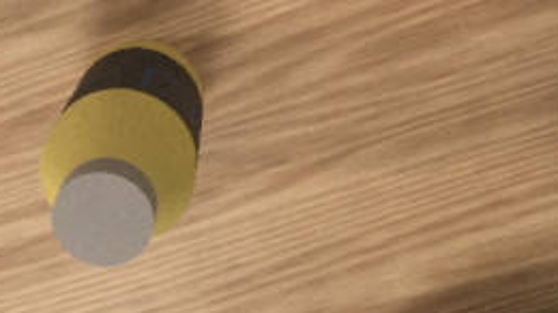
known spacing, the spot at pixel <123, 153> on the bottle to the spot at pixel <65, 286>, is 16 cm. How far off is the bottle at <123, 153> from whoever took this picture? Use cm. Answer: about 30 cm
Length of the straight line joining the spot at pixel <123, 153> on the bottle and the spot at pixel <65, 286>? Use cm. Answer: 16 cm
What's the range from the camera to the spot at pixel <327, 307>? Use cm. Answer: about 44.8 cm
